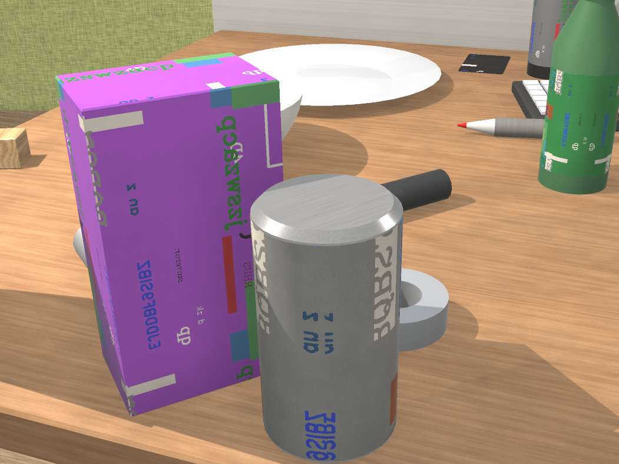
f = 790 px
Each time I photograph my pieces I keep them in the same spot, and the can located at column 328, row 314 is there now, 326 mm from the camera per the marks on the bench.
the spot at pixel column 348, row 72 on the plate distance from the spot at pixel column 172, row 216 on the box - 628 mm
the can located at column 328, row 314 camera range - 326 mm
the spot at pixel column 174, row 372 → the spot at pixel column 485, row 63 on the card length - 714 mm
